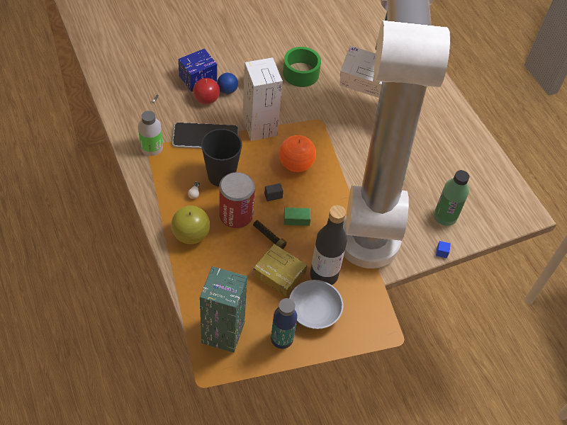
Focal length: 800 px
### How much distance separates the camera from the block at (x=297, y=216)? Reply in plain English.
Relative to the camera, the block at (x=297, y=216) sits at a depth of 1.72 m.

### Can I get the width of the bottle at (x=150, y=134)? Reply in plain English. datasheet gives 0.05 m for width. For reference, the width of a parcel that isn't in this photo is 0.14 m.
Width-wise, the bottle at (x=150, y=134) comes in at 0.05 m.

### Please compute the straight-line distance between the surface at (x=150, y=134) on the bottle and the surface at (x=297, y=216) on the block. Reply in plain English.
From the surface at (x=150, y=134) on the bottle to the surface at (x=297, y=216) on the block it is 0.39 m.

